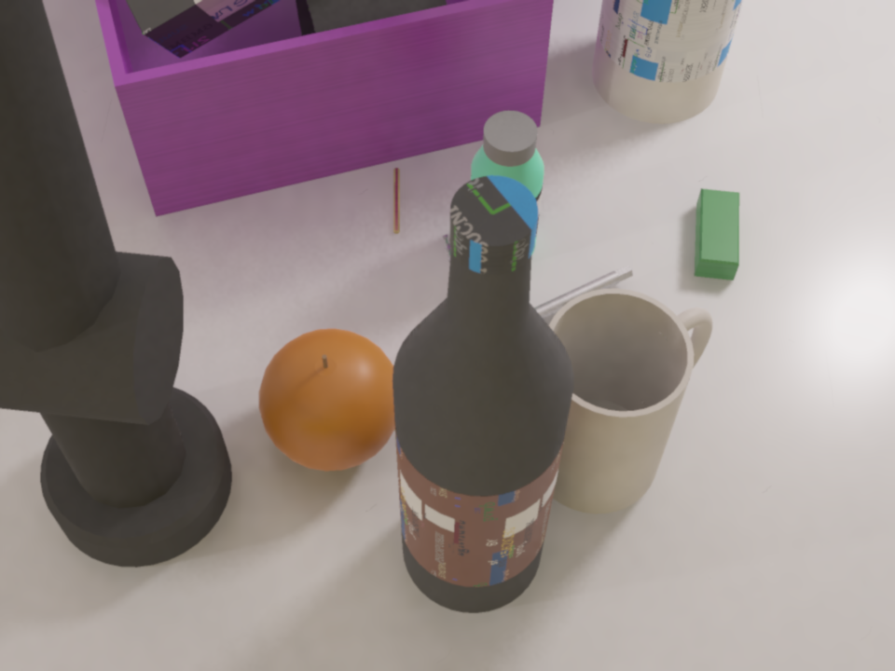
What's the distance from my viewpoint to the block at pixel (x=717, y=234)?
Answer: approx. 767 mm
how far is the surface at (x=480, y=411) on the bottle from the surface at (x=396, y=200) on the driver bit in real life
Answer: approx. 335 mm
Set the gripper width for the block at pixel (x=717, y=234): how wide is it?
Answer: approx. 26 mm
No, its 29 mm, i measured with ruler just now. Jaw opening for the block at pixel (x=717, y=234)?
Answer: 29 mm
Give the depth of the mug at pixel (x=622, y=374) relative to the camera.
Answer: approx. 760 mm
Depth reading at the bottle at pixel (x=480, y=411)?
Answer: approx. 534 mm
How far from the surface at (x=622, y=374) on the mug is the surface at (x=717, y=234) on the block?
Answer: approx. 145 mm
